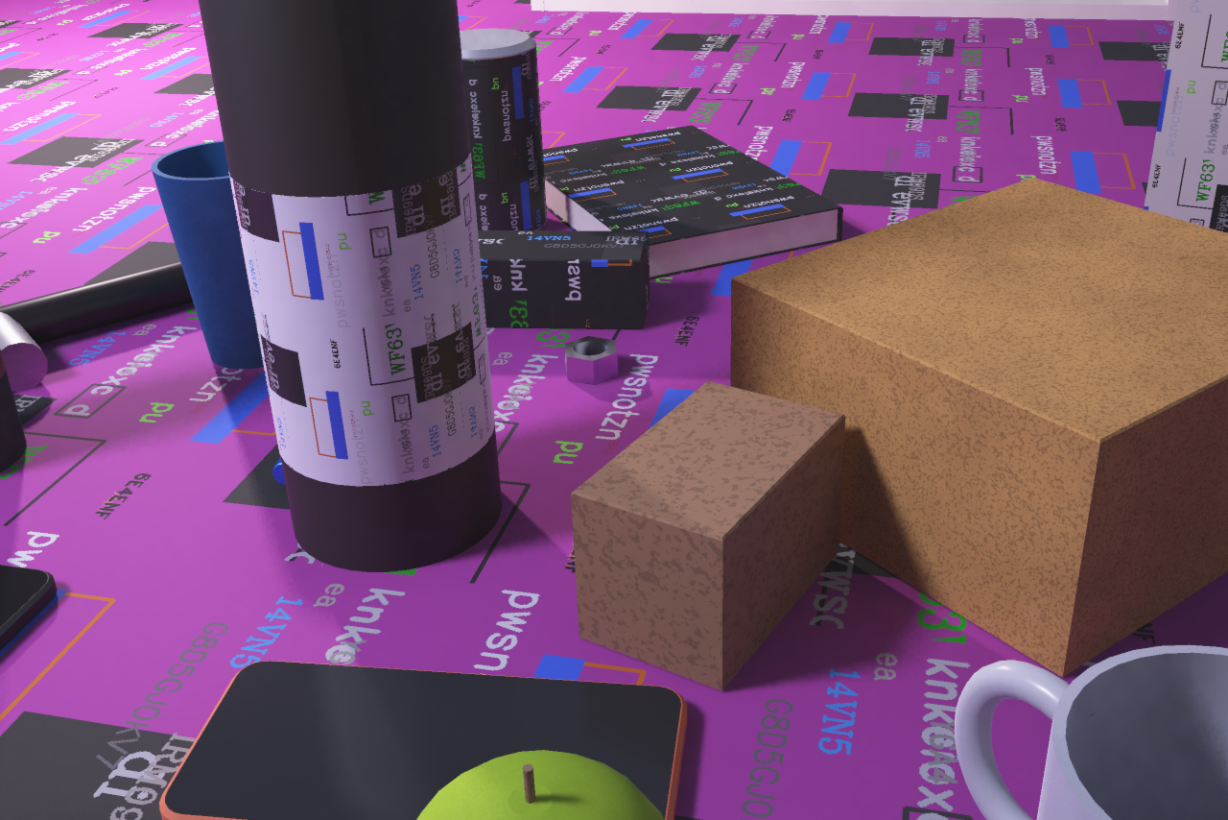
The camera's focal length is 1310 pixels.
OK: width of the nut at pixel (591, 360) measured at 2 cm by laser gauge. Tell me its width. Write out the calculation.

True span = 2.0 cm (your figure)
Answer: 2.0 cm
